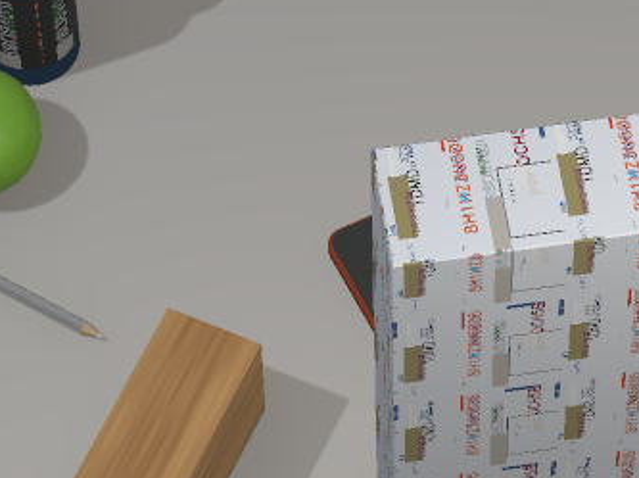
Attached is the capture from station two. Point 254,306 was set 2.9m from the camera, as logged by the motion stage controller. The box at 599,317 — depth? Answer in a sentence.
The camera is 2.55m from the box at 599,317.
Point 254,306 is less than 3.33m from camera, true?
Yes.
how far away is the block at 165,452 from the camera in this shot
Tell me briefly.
2.76m from the camera.
